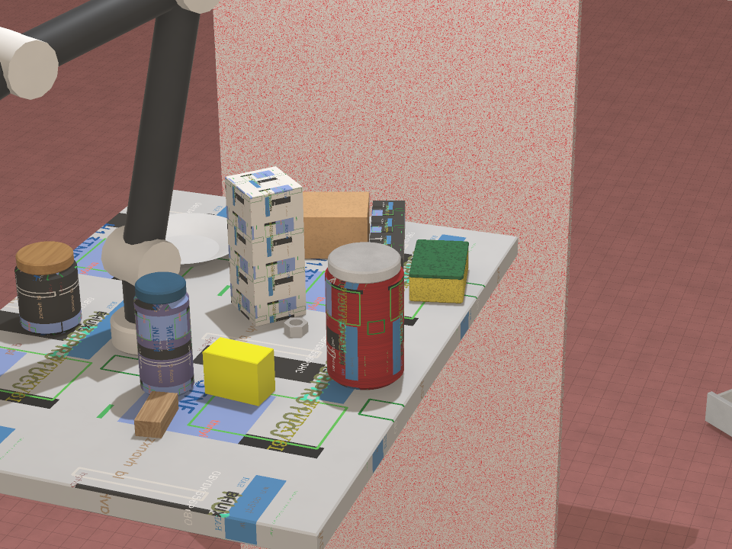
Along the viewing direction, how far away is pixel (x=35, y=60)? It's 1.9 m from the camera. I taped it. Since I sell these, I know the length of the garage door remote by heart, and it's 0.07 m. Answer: 1.9 m
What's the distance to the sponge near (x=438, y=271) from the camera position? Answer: About 2.25 m
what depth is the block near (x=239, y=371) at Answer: About 2.01 m
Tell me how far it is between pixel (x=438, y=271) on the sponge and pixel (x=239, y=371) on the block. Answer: About 0.37 m
